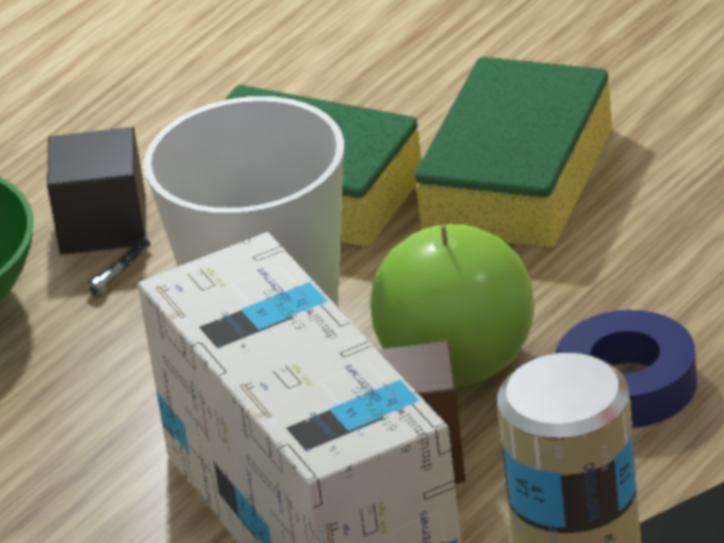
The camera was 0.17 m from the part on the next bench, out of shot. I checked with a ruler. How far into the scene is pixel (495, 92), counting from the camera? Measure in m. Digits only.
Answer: 1.87
